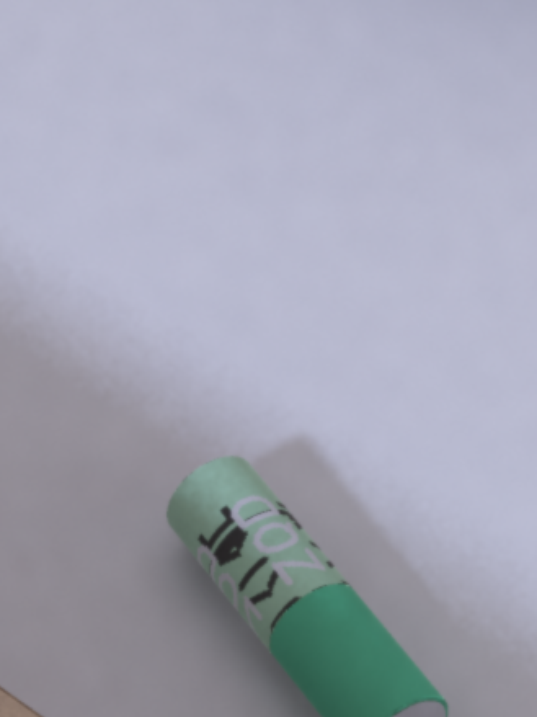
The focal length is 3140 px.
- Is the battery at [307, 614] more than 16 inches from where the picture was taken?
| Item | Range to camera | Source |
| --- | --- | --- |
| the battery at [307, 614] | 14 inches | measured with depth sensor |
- No
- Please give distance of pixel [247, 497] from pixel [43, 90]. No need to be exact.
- About 4 inches
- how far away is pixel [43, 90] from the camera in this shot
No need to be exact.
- About 17 inches
